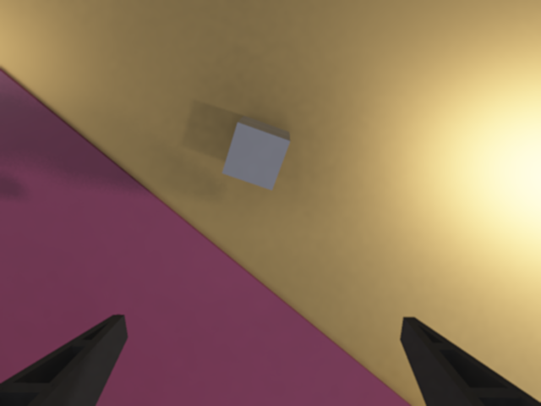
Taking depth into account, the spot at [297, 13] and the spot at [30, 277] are 8.2 inches apart.
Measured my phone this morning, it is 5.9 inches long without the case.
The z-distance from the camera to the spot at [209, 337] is 8.3 inches.
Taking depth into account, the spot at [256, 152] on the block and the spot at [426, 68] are 3.4 inches apart.
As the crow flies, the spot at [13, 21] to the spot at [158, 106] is 2.8 inches.
